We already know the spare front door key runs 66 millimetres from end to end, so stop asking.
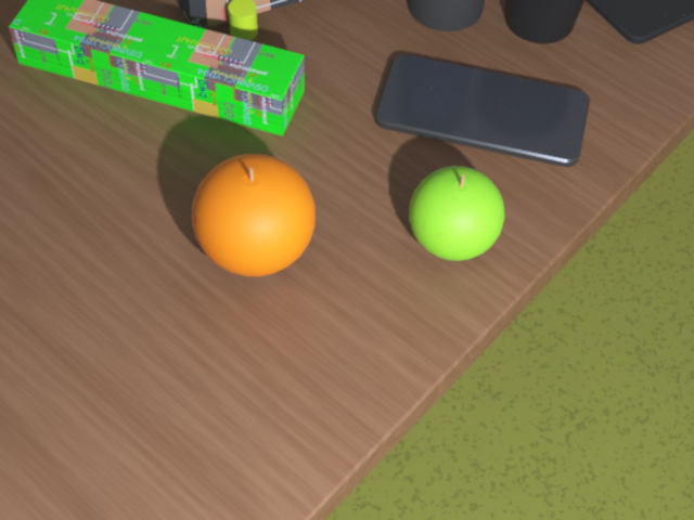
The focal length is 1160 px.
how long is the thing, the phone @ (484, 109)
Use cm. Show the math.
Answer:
Distance from the camera ≈ 84.0 cm
Endpoints: (383, 88), (584, 131)
Size in pixels = √((584 − 383)² + (131 − 88)²) = 206 px
Actual size = distance from the camera × size in pixels / focal length = 84.0 × 206 / 1160 = 14.9 cm
